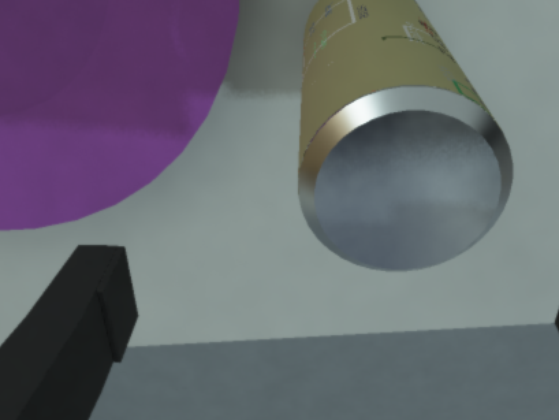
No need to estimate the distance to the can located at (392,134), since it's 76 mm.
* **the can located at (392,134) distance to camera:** 76 mm.
